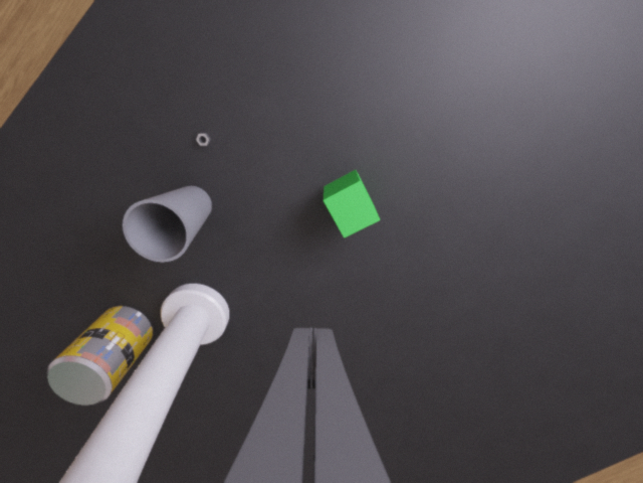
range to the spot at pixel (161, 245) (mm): 365
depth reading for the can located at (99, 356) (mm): 398
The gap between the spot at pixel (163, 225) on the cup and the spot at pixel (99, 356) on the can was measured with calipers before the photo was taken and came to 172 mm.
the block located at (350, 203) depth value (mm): 356
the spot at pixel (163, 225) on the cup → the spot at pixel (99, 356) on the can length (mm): 172
